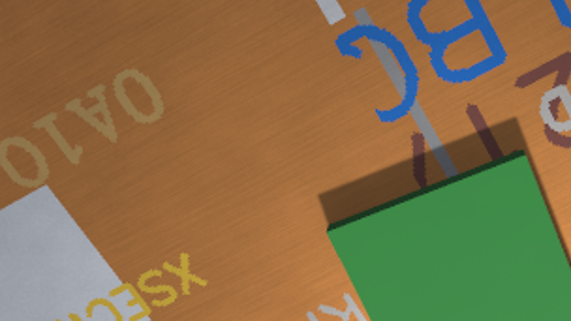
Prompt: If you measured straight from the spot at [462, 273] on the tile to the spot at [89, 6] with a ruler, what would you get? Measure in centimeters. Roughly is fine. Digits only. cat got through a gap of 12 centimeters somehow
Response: 12

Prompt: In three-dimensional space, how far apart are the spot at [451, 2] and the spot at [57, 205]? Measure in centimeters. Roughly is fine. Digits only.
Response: 13

